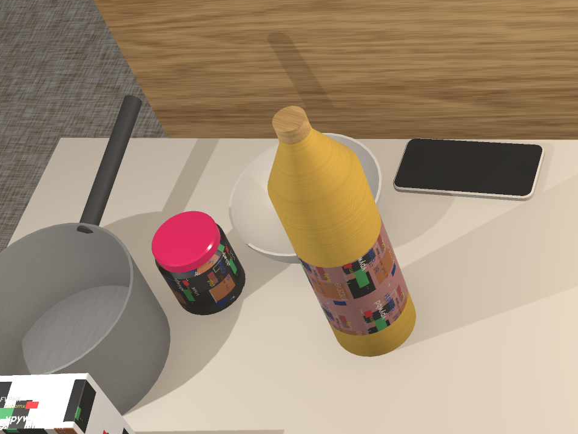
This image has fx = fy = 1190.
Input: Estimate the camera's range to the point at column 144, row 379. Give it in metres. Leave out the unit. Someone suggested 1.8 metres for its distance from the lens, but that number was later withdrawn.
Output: 1.3
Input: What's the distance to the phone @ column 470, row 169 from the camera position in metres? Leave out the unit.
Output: 1.3
